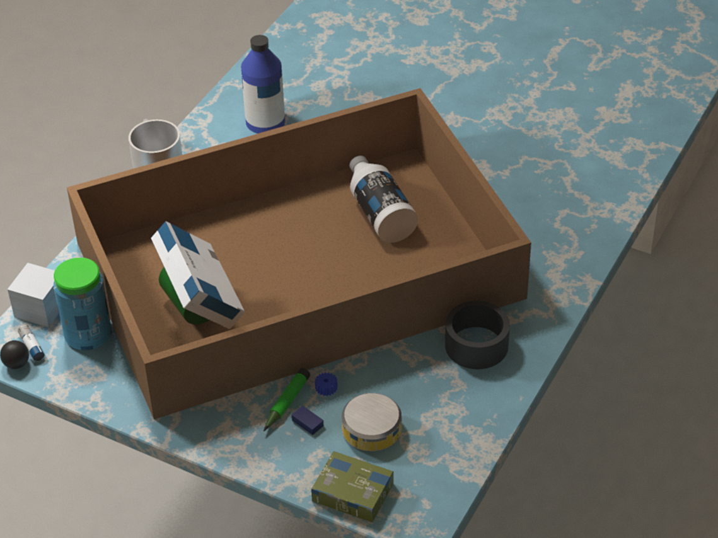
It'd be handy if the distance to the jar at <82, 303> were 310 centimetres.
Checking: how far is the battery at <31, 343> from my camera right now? 248 centimetres
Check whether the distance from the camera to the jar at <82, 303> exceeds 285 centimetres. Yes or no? no
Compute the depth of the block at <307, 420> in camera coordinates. 237 centimetres
